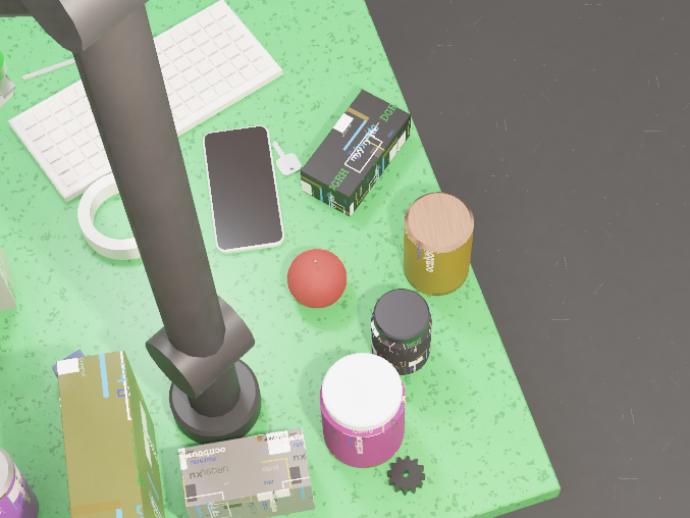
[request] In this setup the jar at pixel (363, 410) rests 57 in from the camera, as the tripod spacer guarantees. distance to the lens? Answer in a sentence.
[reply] The stated value is 57 in.
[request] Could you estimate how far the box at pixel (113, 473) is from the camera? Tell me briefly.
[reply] 52.9 in.
